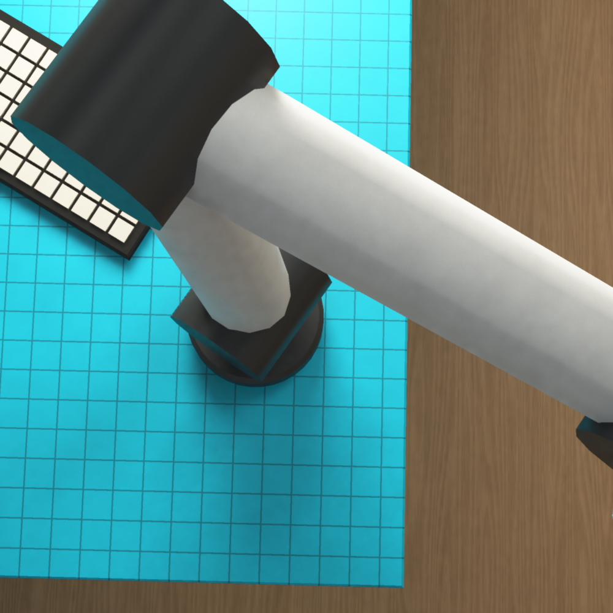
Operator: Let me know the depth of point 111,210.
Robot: about 123.6 centimeters
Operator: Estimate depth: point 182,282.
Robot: about 124 centimeters
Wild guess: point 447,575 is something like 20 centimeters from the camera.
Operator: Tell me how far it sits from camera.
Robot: about 206.2 centimeters
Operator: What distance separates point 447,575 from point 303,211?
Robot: about 146.2 centimeters
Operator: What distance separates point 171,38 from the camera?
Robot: about 64.1 centimeters
